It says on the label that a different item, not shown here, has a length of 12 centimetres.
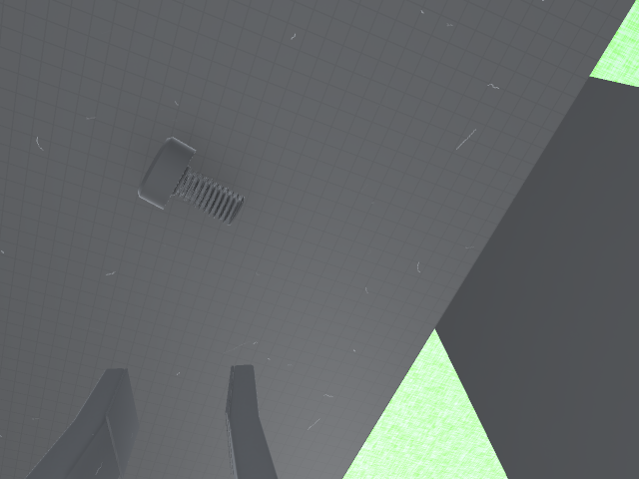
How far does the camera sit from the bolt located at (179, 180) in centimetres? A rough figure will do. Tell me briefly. Looks like 19 centimetres.
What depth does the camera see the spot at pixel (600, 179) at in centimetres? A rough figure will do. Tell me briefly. Depth: 68 centimetres.
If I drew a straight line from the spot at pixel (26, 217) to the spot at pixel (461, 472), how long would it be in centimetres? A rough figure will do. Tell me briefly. 135 centimetres
